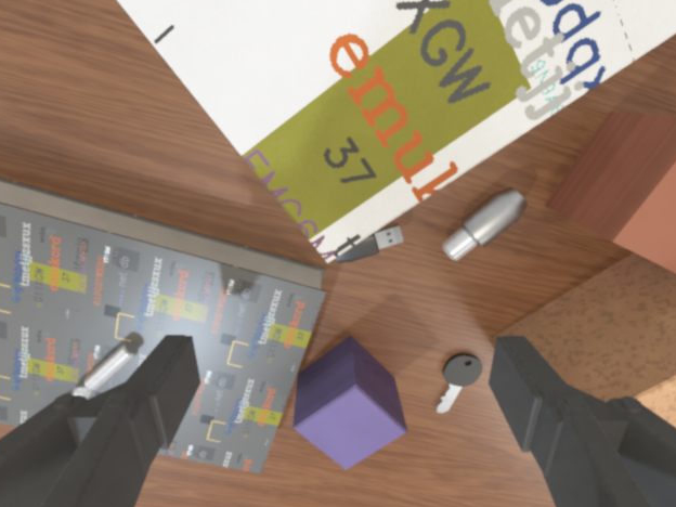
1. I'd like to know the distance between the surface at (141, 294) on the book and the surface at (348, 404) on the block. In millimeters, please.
Around 103 millimeters
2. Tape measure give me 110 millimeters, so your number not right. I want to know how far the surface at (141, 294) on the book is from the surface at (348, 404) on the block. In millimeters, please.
110 millimeters
